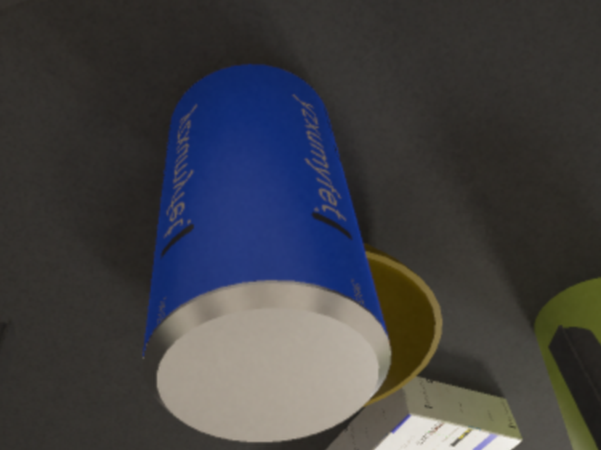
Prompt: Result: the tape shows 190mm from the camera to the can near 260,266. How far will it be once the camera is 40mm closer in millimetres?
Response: 150mm.

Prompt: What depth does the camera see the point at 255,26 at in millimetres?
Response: Approximately 285mm.

